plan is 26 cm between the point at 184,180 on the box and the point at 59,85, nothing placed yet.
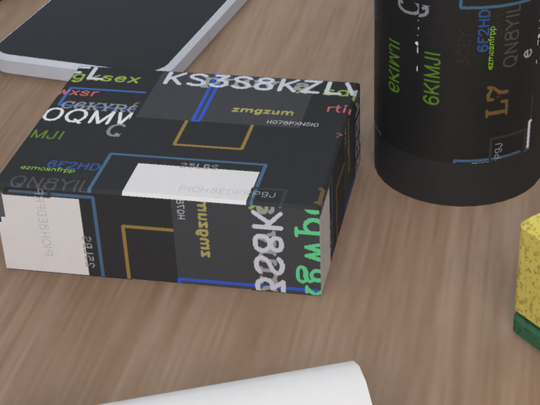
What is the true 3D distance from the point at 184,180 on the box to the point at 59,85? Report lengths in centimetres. 13 cm
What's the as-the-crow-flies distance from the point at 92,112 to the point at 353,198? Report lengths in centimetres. 8.2 cm
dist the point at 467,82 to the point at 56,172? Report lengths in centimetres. 11.7 cm
